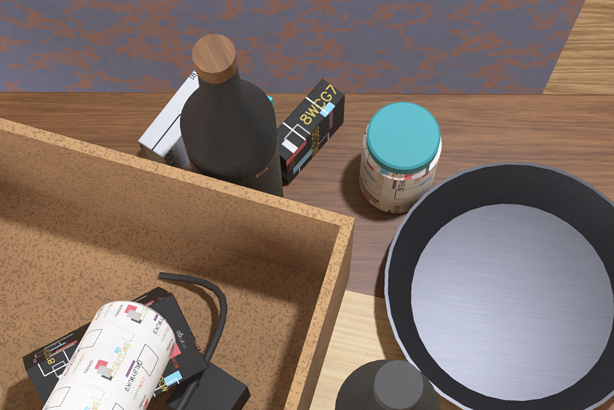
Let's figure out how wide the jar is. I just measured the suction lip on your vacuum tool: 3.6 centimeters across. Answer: approximately 6.6 centimeters
